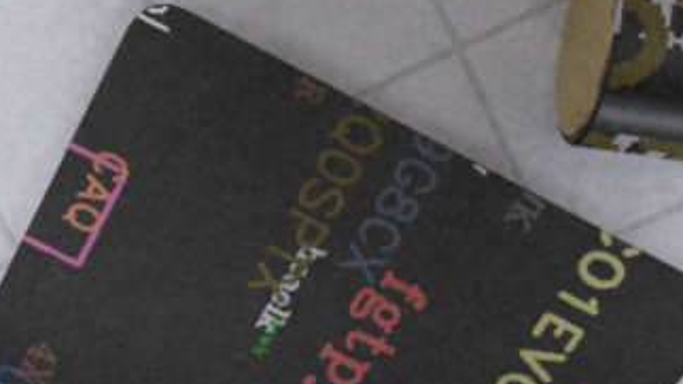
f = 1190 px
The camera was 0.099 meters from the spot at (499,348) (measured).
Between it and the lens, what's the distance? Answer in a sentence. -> The depth is 0.099 meters.
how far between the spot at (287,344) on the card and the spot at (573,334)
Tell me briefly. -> Straight line: 0.023 meters.
